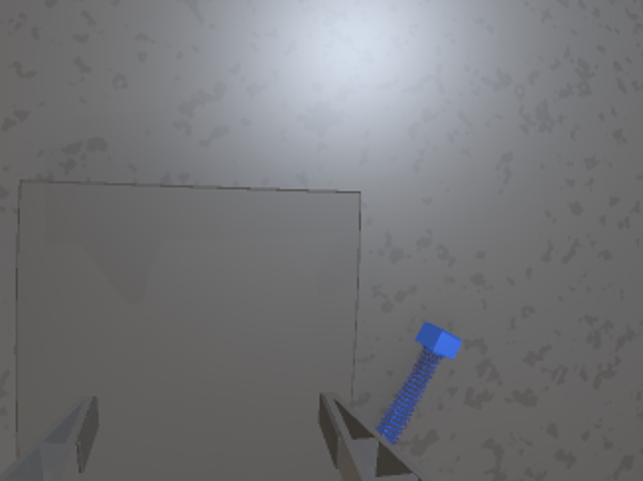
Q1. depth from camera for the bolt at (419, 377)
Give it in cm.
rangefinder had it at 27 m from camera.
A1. 27 m can't be right. It looks like about 27 centimeters.

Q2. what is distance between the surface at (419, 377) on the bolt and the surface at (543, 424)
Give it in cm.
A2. 8 centimeters

